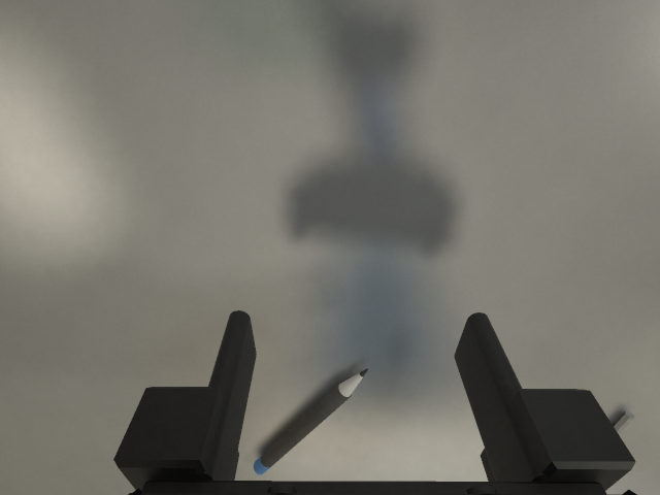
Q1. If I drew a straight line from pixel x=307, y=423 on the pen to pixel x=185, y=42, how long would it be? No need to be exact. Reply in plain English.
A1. Approximately 0.17 metres.

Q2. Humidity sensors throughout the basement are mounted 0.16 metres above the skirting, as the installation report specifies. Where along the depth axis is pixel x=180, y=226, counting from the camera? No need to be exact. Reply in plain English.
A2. Pixel x=180, y=226 sits about 0.14 metres away.

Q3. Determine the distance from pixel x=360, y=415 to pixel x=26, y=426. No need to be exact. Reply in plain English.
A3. roughly 0.21 metres

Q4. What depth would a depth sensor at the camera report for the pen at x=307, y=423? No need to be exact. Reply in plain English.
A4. It's roughly 0.18 metres from the lens.

